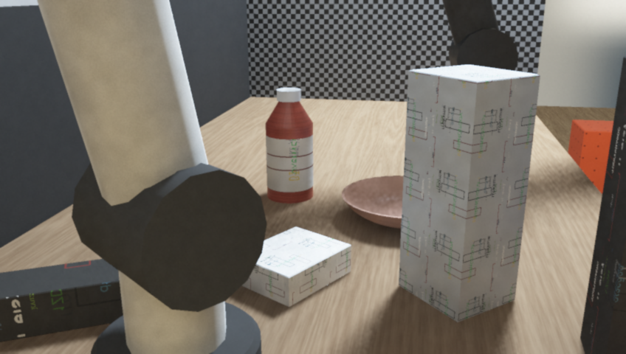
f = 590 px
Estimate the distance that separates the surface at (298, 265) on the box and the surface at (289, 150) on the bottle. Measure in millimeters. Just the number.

239

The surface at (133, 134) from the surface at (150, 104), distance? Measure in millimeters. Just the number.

19

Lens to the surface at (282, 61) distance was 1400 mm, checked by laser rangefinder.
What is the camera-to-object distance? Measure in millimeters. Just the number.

1400

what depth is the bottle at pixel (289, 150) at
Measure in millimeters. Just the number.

706

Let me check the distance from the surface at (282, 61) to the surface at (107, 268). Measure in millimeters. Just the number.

988

